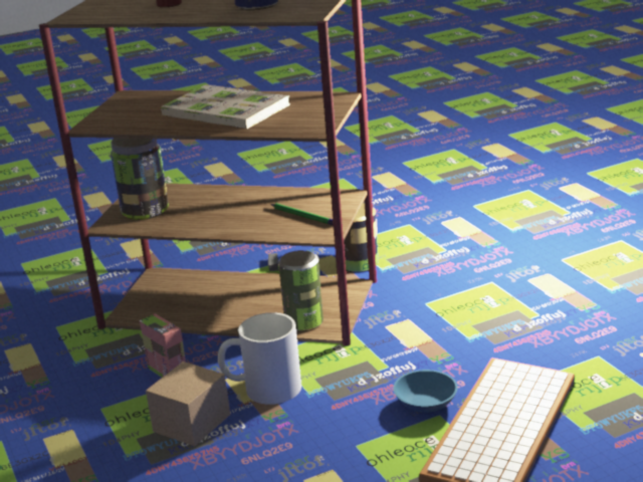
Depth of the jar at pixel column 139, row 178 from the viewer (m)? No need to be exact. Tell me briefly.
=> Approximately 1.8 meters.
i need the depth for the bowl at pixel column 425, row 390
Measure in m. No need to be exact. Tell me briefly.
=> 1.6 meters from the camera.
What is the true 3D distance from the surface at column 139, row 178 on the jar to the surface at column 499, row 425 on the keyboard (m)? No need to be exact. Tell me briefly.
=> It comes to 0.7 meters.
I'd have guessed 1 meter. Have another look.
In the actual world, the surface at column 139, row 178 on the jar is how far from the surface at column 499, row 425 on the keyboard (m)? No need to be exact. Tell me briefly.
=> Looks like 0.7 meters.
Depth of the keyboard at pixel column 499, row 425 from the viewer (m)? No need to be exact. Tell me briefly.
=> About 1.5 meters.
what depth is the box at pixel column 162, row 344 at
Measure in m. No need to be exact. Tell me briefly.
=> It's about 1.6 meters away.
